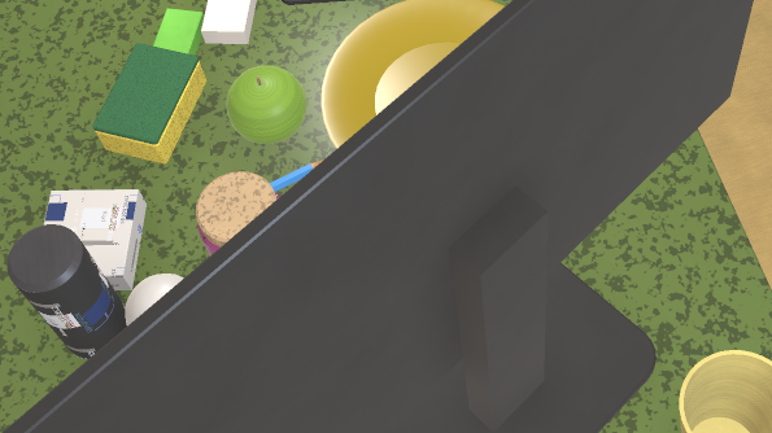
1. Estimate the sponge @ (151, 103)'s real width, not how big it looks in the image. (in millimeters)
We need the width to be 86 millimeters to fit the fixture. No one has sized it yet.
approximately 68 millimeters
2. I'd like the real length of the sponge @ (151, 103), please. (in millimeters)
approximately 98 millimeters
